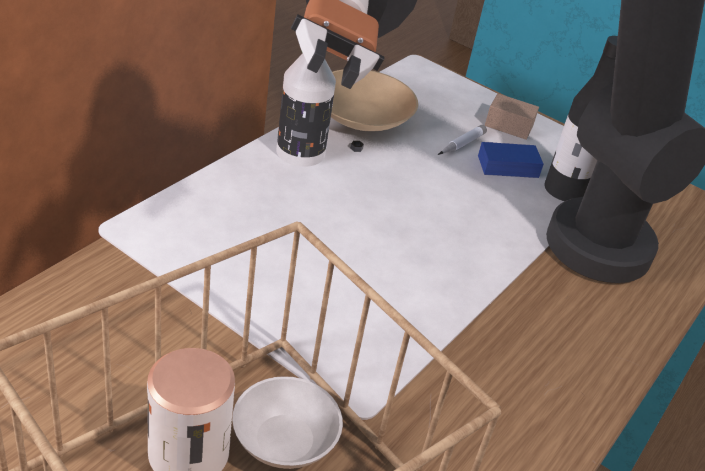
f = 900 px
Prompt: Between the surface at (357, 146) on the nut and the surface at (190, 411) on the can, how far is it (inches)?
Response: about 23.4 inches

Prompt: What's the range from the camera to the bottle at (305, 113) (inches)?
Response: about 45.6 inches

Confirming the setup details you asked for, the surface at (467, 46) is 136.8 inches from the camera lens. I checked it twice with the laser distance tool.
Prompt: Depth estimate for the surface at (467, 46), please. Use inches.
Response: 136.8 inches

